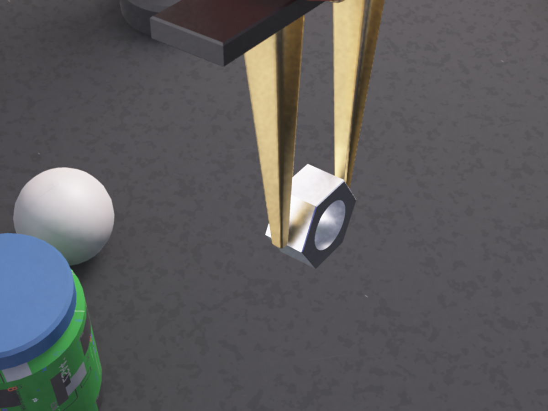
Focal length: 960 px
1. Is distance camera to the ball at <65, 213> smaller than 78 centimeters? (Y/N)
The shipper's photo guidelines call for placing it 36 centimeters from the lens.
Y.
